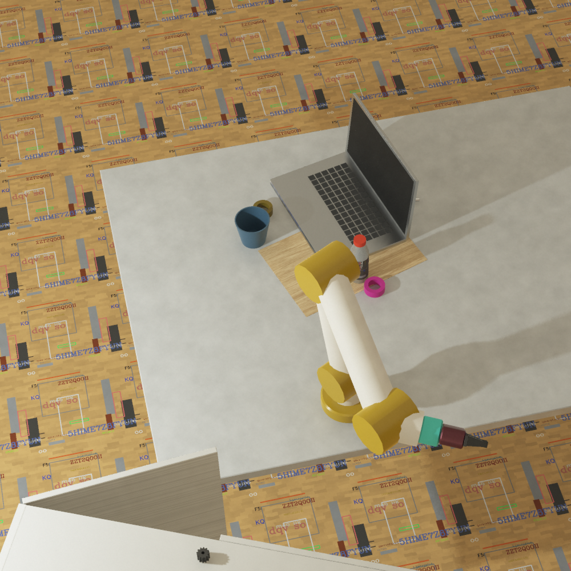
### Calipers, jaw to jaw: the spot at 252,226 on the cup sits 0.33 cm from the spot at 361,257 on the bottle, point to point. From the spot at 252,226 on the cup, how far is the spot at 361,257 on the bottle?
0.33 cm can't be right. It looks like about 0.33m.

